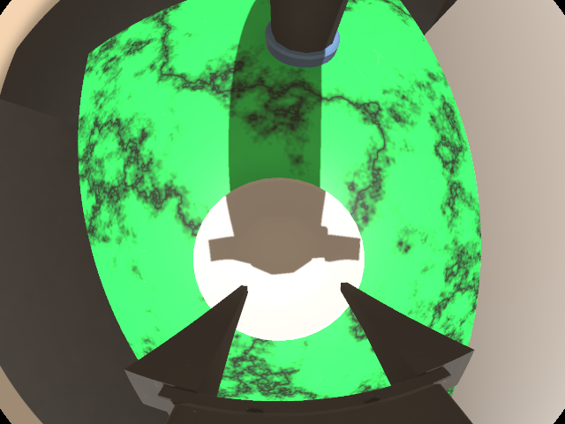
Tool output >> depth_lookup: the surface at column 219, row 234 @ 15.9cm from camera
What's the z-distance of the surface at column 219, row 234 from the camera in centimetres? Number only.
15.9
